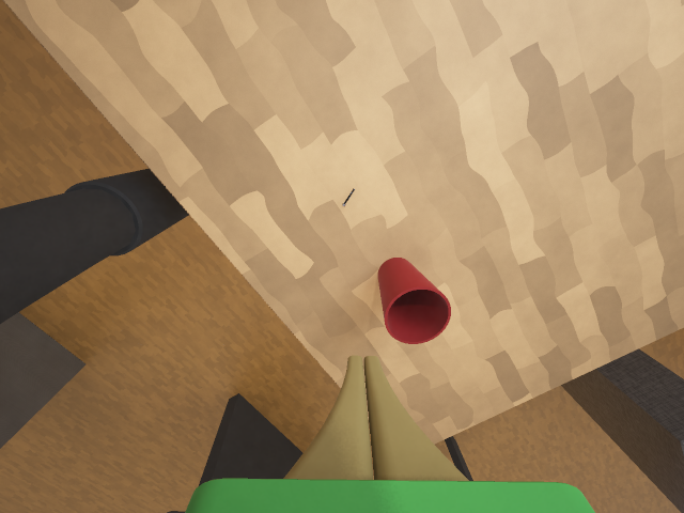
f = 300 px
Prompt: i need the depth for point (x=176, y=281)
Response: 53.8 inches from the camera.

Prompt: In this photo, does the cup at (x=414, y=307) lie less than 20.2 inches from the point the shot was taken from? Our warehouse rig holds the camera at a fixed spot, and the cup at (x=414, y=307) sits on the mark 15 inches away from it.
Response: yes

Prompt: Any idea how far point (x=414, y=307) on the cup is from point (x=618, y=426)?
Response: 59.8 inches

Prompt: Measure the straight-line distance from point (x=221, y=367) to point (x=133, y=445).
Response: It comes to 31.2 inches.

